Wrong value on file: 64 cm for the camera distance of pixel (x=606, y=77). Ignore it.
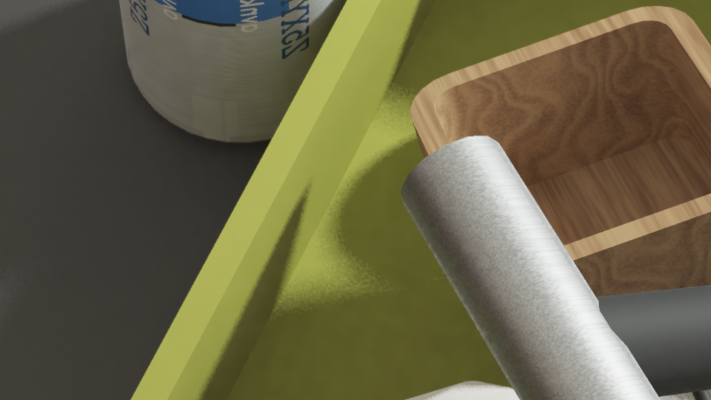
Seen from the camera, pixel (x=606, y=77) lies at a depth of 70.4 cm.
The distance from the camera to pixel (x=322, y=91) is 68.7 cm.
